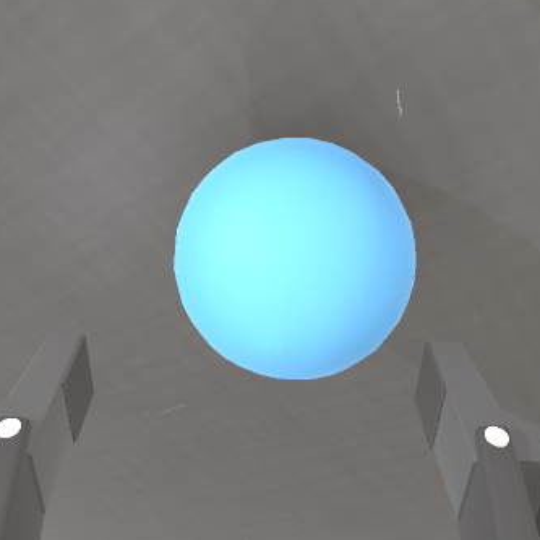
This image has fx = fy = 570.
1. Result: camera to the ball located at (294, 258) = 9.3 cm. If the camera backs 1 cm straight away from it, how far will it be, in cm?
10.3 cm.
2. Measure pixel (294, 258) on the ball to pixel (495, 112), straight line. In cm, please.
About 5.6 cm.
